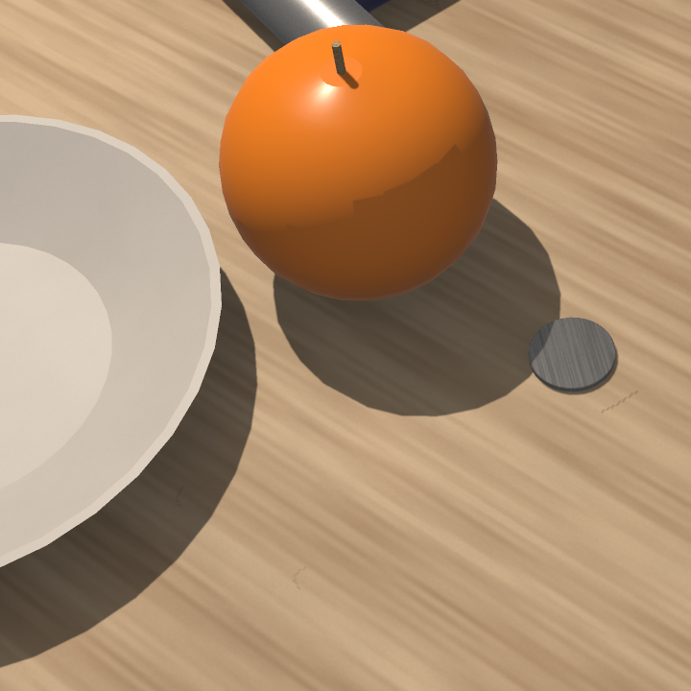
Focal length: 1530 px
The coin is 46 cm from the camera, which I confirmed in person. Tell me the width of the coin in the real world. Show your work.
Depth = 46.0 cm (as stated)
Edges: (529, 354), (615, 354)
Apparent span = 615 - 529 = 86 px
True span = depth * apparent span / focal length = 46.0 * 86 / 1530 = 2.6 cm
